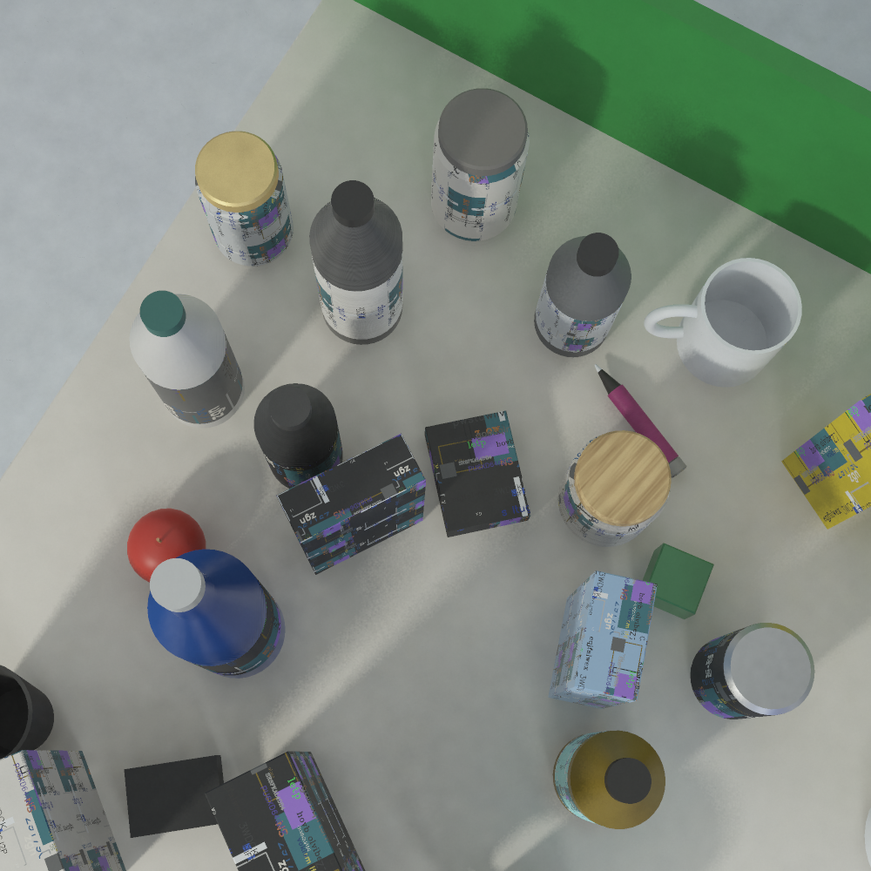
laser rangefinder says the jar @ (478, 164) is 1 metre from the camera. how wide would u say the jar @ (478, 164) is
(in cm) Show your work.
Distance from the camera = 100.0 cm (your figure)
Edges: (433, 158), (524, 171)
Apparent size = sqrt((524 - 433)^2 + (171 - 158)^2) = 92 px
Focal length: about 1310 px
Actual size = distance from the camera * apparent size / focal length = 100.0 * 92 / 1310 = 7.0 cm
